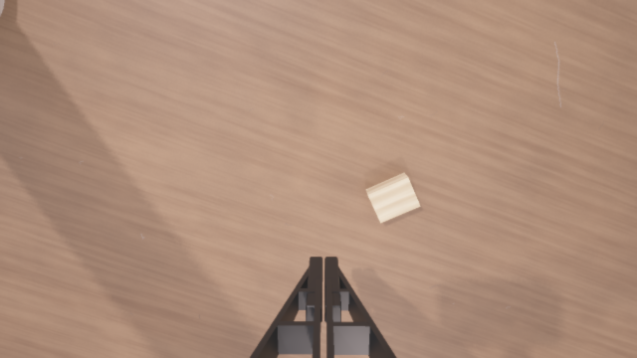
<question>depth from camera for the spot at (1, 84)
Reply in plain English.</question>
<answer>Looks like 217 mm.</answer>
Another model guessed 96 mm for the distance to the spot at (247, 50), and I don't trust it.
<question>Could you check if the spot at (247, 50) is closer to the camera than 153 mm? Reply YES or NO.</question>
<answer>NO</answer>
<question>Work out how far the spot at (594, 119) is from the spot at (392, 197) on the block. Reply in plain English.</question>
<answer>The distance is about 127 mm.</answer>
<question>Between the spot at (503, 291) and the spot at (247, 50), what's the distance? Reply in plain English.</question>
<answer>roughly 227 mm</answer>
